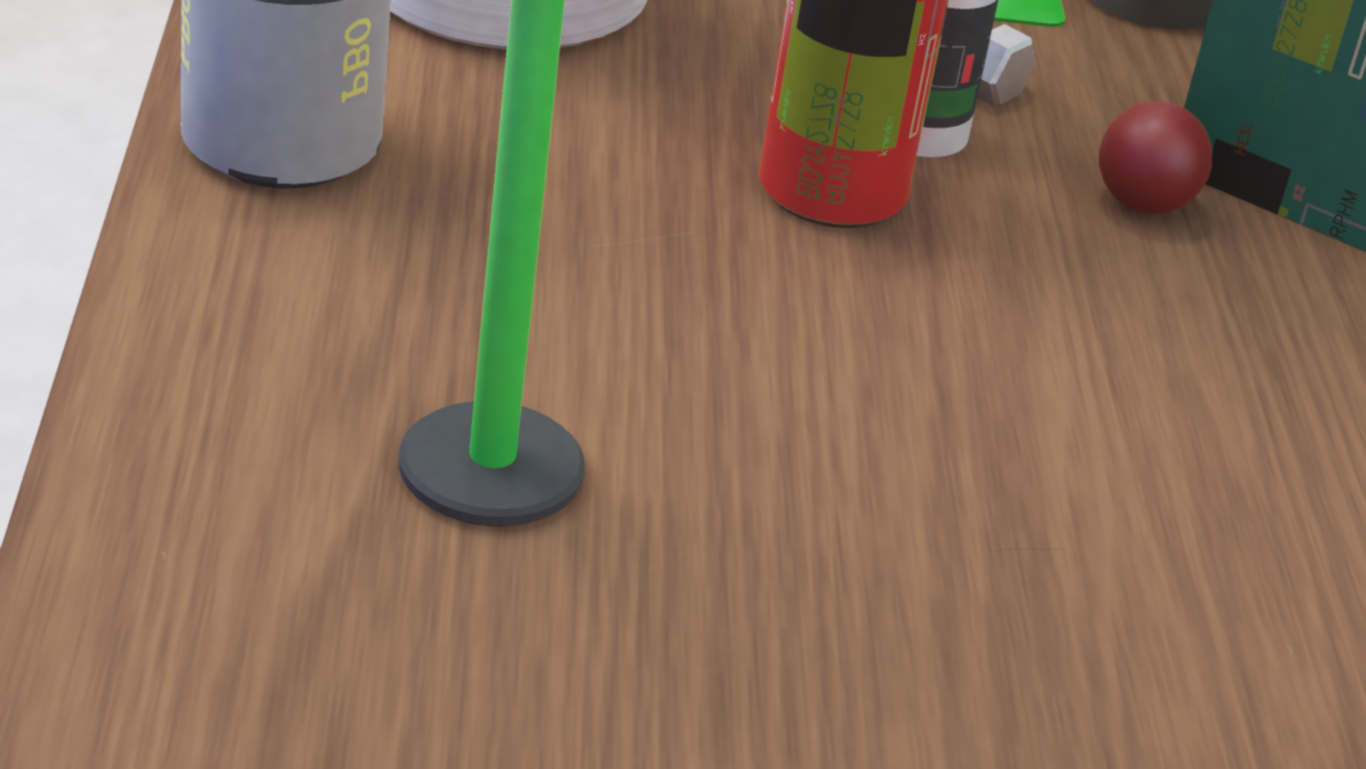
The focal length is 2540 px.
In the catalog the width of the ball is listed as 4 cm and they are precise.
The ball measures 4 cm across.
